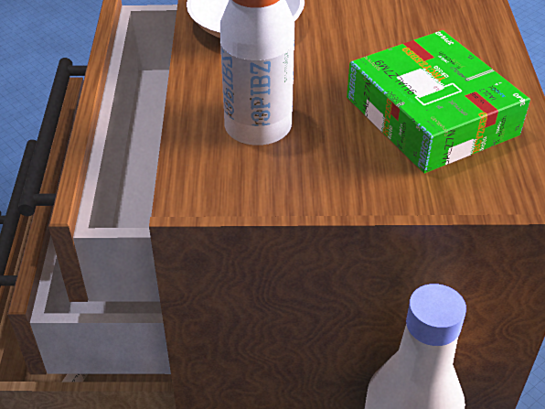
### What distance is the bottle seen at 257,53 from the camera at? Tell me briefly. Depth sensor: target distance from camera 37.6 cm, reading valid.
Relative to the camera, the bottle seen at 257,53 sits at a depth of 37.6 cm.

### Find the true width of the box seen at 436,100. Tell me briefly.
Width-wise, the box seen at 436,100 comes in at 7.3 cm.

